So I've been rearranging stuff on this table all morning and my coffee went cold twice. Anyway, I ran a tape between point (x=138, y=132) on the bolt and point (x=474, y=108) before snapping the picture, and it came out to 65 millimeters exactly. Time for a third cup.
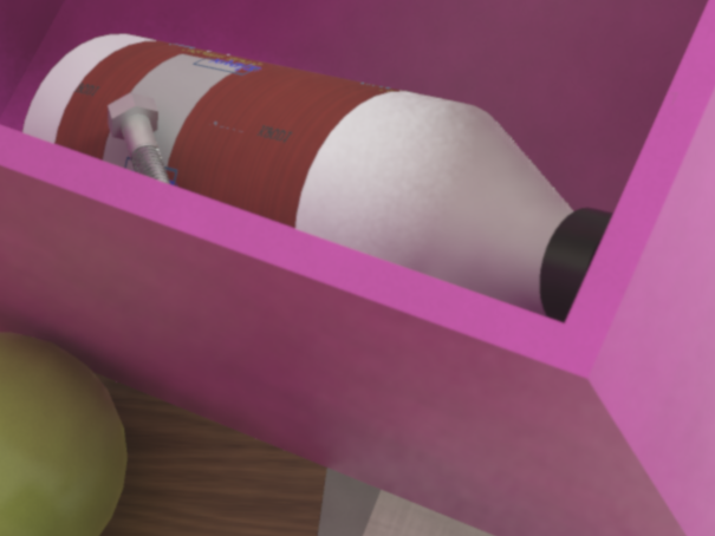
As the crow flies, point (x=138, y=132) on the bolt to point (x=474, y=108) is 65 millimeters.
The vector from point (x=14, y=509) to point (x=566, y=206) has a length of 127 millimeters.
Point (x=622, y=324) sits 239 millimeters from the camera.
